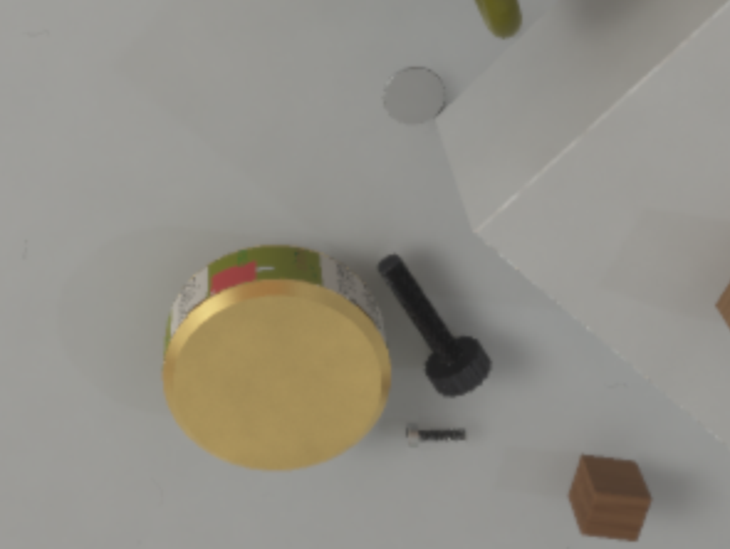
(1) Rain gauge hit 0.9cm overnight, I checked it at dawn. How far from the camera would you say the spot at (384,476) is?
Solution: 57.7cm.
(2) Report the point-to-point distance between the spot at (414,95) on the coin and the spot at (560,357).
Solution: 12.9cm.
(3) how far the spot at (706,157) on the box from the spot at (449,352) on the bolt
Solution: 14.8cm.
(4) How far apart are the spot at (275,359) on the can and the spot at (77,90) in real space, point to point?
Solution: 12.2cm.
